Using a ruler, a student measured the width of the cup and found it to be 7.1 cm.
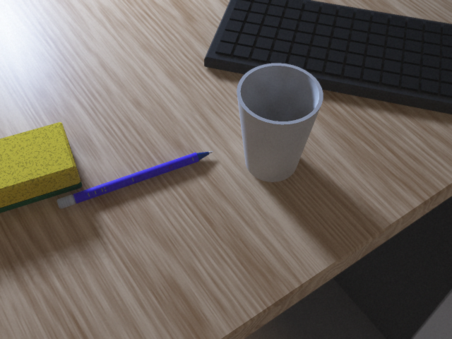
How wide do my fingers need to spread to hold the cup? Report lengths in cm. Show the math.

True size = 7.1 cm (from the question)
So the width is 7.1 cm.
